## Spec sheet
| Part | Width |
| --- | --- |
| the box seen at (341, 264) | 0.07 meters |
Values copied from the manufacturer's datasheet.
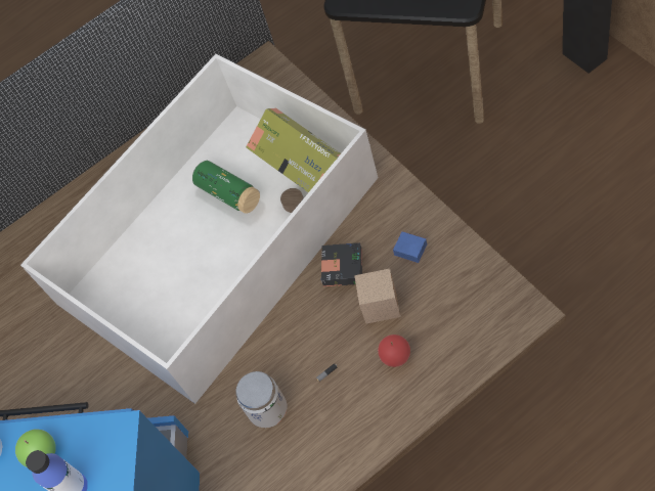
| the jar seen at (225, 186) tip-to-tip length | 0.14 meters. |
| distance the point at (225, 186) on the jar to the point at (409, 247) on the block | 0.36 meters. |
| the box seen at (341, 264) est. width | 0.07 meters. |
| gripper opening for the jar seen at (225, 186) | 0.05 meters. |
